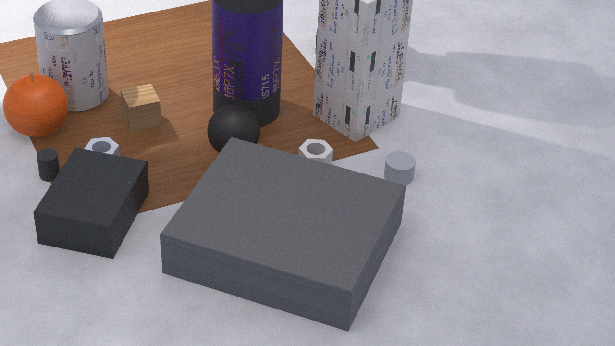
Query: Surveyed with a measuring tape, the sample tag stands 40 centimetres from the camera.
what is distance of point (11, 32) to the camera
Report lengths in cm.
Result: approx. 139.2 centimetres
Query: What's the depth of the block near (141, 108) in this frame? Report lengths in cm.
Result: approx. 123.1 centimetres
